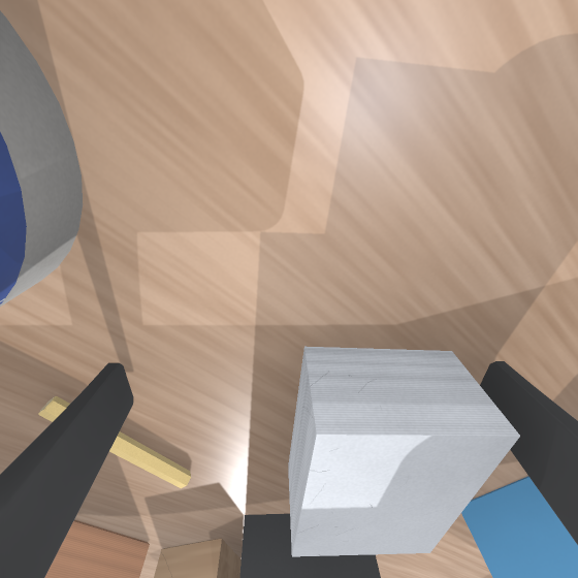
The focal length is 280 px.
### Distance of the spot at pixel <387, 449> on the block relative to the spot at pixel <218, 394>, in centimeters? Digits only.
5

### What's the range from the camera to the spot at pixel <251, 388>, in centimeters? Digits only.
8.5

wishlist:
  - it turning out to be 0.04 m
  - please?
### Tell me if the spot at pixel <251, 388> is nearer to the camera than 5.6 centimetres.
No

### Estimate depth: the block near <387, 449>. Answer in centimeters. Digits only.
5.9

